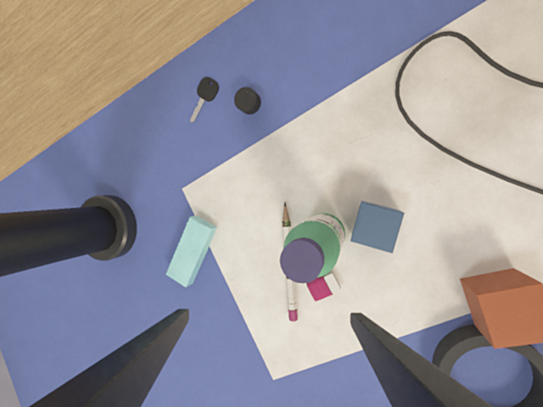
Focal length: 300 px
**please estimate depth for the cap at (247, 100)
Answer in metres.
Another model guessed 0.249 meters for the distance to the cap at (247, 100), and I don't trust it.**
About 0.334 meters

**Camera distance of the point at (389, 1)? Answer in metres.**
About 0.302 meters

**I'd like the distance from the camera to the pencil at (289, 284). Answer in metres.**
About 0.337 meters

